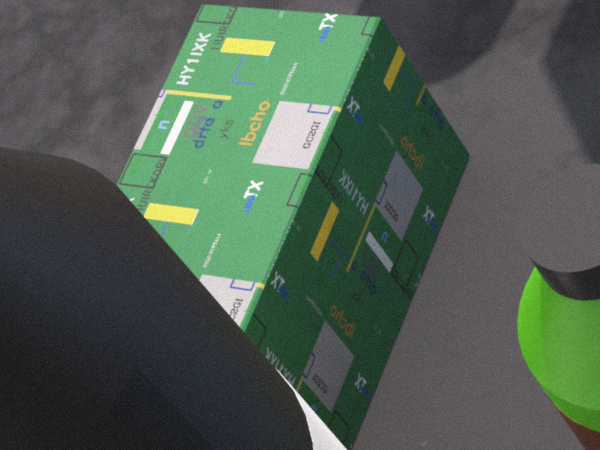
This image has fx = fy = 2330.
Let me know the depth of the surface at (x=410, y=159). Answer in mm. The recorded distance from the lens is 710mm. Depth: 710mm.
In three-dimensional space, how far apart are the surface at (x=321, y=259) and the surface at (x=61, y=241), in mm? Straight line: 237mm.
